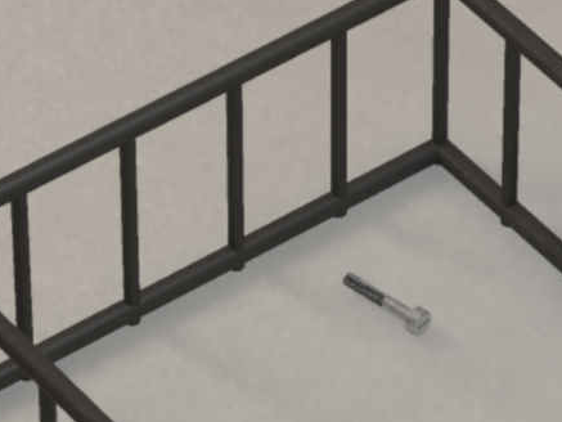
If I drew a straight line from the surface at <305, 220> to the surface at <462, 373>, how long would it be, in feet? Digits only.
0.3
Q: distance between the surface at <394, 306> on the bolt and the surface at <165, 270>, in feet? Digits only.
0.3
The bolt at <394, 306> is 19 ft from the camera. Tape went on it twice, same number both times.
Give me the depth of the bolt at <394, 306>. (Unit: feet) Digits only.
19
